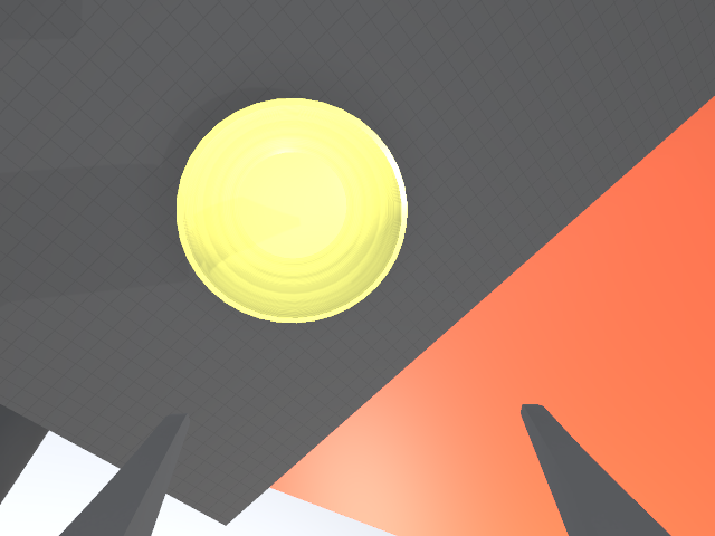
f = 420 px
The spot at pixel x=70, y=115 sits 21 centimeters from the camera.
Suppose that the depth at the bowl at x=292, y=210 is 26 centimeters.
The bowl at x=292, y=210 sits 26 centimeters from the camera.
